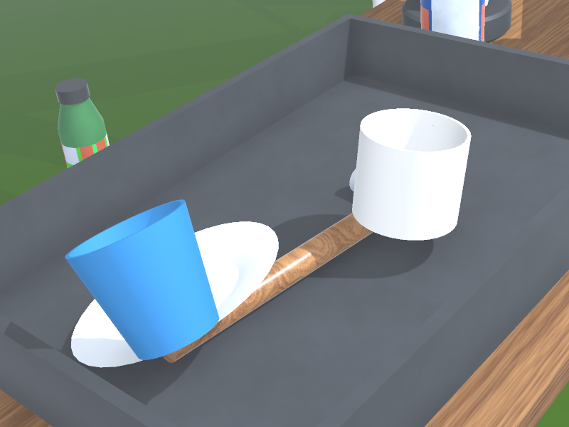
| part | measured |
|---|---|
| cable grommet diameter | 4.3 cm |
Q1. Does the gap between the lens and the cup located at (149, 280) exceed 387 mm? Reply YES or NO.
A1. YES

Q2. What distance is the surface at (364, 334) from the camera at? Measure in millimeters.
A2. ~720 mm

